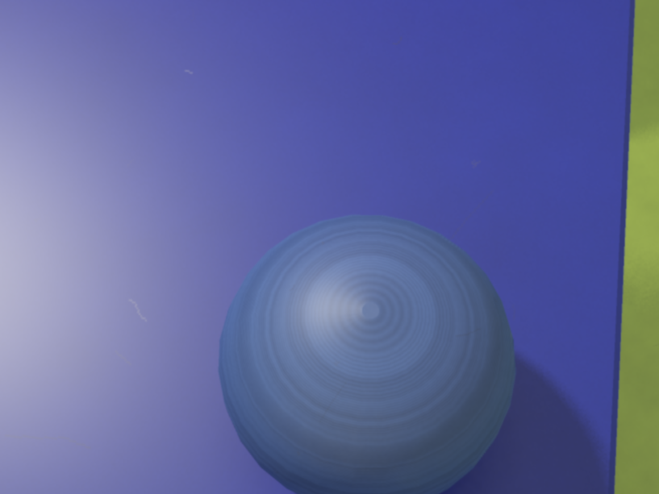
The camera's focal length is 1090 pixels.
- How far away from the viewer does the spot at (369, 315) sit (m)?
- 0.217 m
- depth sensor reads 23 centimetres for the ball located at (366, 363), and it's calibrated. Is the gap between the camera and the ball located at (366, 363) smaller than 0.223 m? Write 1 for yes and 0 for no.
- 0
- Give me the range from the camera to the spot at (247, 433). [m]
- 0.249 m
